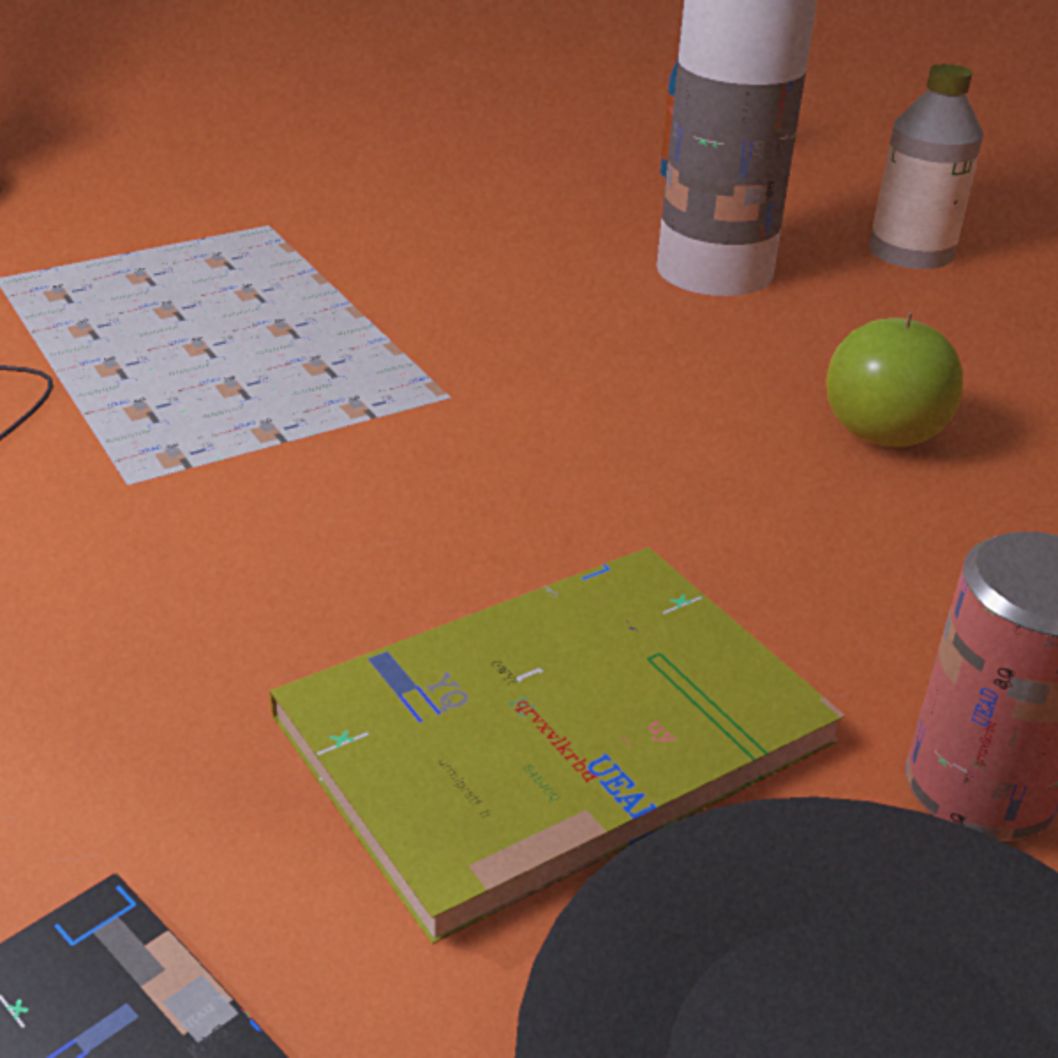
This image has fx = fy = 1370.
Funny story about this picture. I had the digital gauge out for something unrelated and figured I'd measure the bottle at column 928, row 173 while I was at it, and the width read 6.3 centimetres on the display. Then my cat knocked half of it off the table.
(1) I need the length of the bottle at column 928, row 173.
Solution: approximately 14.8 centimetres
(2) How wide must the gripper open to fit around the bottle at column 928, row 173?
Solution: 6.3 centimetres
